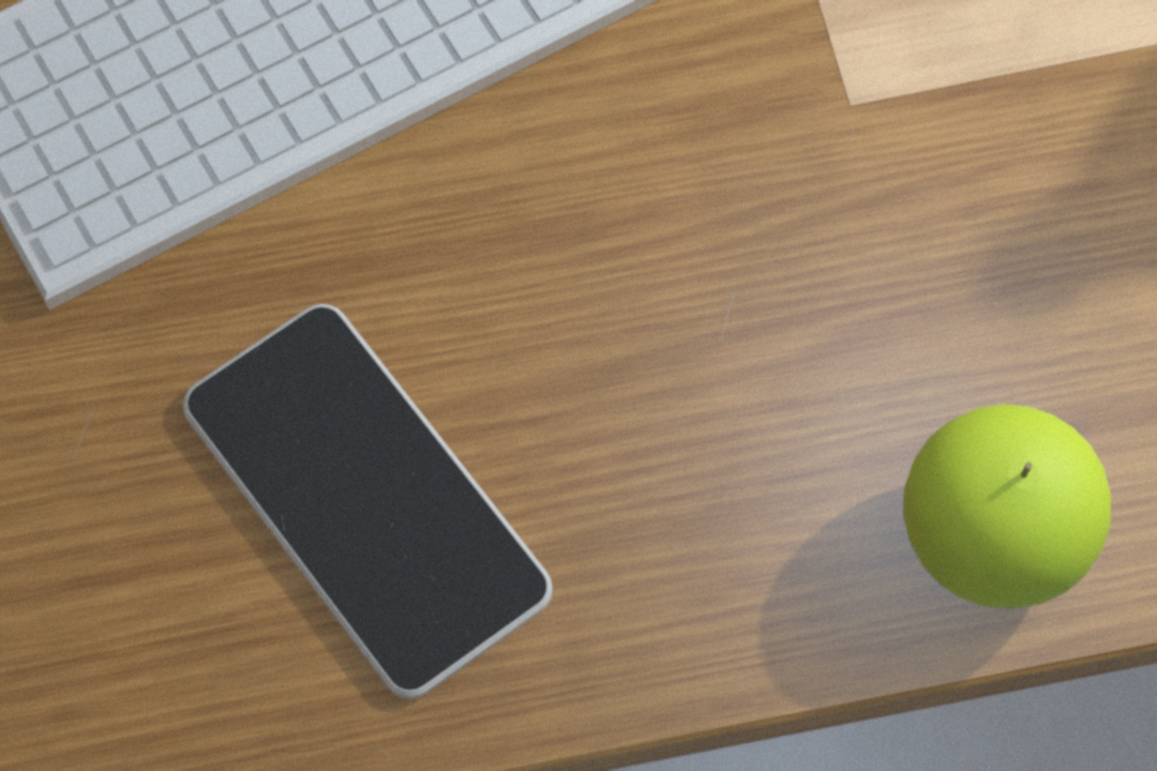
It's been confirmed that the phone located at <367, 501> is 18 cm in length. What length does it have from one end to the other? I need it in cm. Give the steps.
Physical size = 18.0 cm (as stated)
No estimate is needed, so the answer is 18.0 cm.
